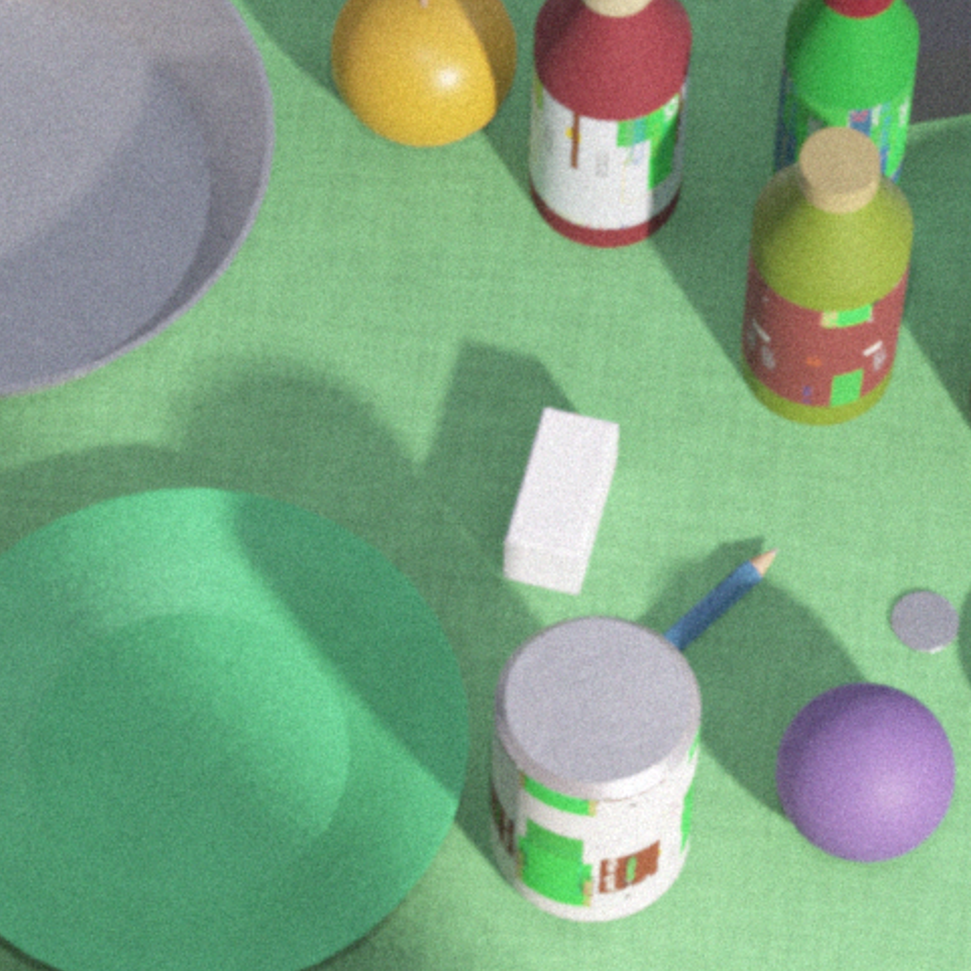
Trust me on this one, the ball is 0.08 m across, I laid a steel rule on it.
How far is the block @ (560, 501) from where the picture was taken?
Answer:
2.55 m
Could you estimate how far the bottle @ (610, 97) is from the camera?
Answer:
2.56 m
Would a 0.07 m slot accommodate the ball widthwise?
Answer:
No
